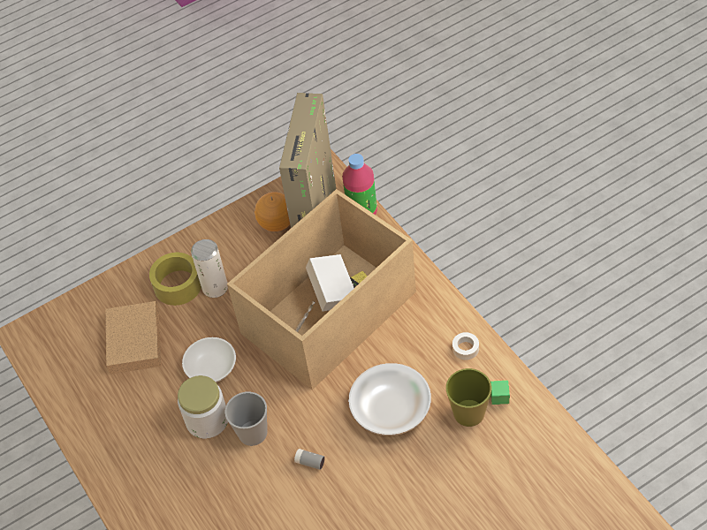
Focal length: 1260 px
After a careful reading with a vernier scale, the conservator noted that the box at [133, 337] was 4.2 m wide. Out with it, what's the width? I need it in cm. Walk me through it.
4.2 m can't be right, so I'll go by the picture.
Depth ≈ 247.4 cm
Edges: (106, 339), (159, 336)
Apparent span = √((159 - 106)² + (339 - 336)²) = 53 px
True span = depth × apparent span / focal length = 247.4 × 53 / 1260 = 10.4 cm
